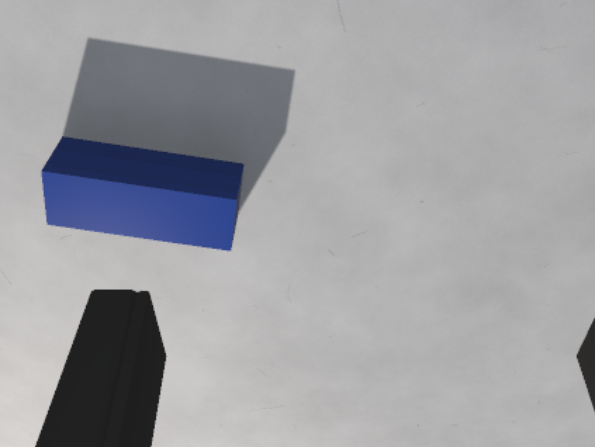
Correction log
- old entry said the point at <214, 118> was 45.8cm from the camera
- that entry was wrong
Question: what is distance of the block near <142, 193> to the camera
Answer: The block near <142, 193> sits about 34.3cm away.

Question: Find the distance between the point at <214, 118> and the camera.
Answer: That's 35.3cm.

